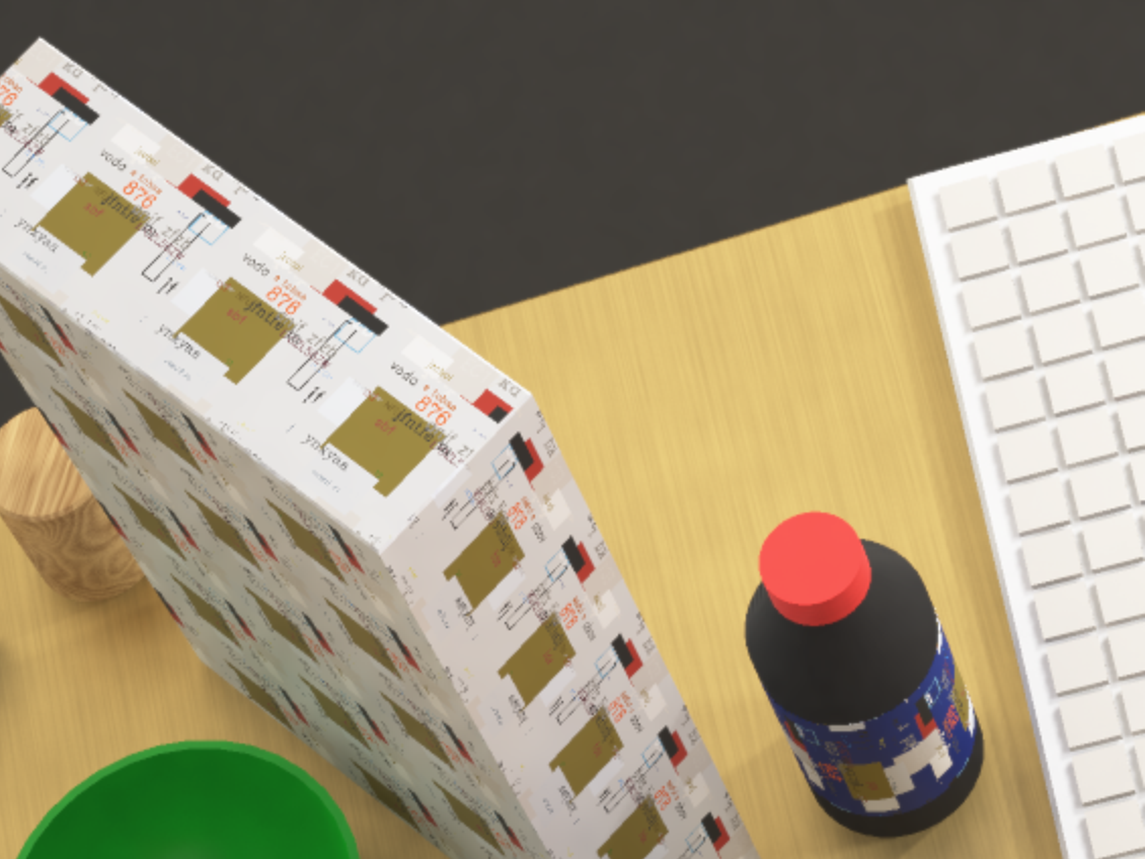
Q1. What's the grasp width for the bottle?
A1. Around 5 centimetres across.

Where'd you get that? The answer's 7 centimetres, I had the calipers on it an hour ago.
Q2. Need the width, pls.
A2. 7 centimetres

